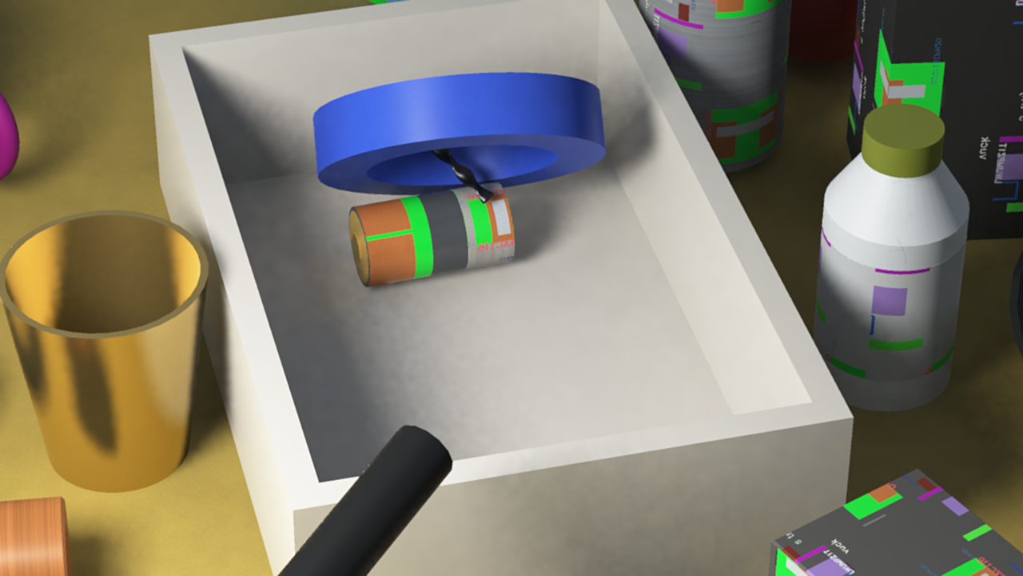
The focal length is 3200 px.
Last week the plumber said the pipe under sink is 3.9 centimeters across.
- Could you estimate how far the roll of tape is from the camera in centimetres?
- Around 120.9 centimeters.
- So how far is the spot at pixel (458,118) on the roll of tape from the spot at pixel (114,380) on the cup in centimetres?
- Around 16.6 centimeters.
